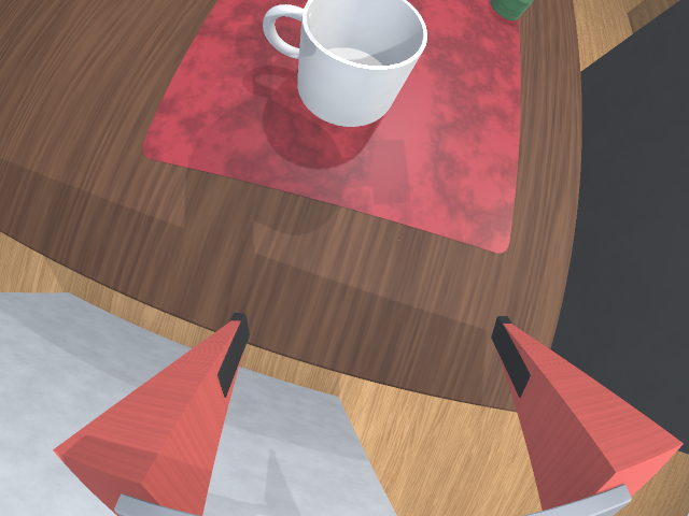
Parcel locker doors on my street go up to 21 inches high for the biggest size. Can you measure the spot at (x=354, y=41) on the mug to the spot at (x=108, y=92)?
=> 10 inches
